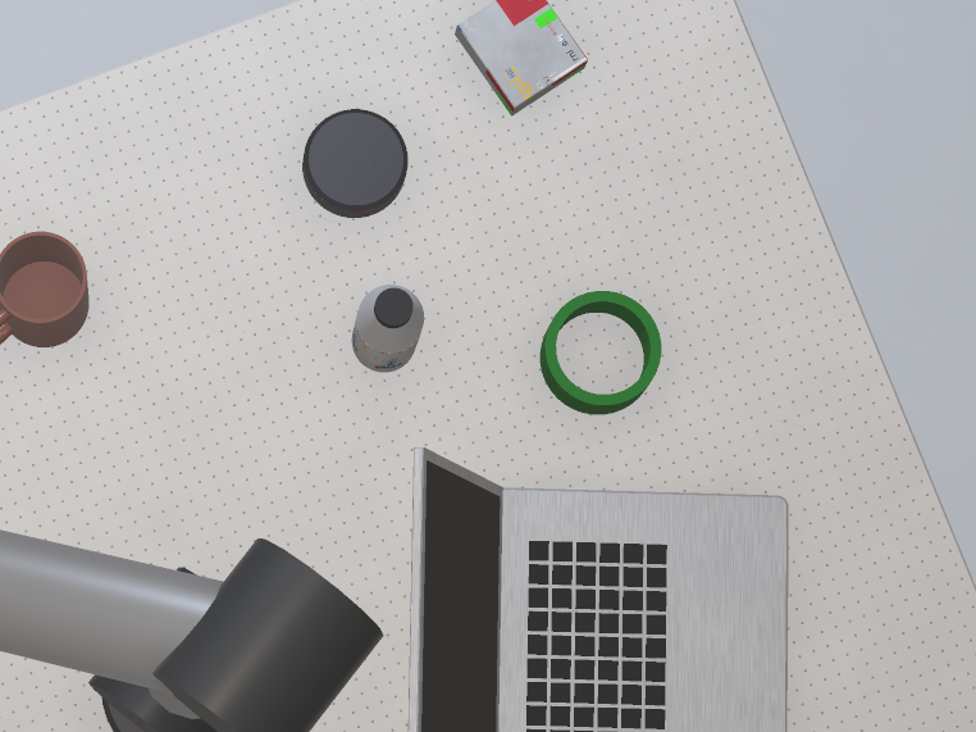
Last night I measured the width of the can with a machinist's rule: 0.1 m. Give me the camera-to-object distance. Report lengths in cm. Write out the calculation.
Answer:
Physical size ≈ 10.0 cm (given)
Endpoints: (302, 163), (407, 163)
Size in pixels = 407 - 302 = 105 px
Focal length ≈ 4240 px
Depth = focal length * physical size / size in pixels = 4240 * 10.0 / 105 = 403.8 cm
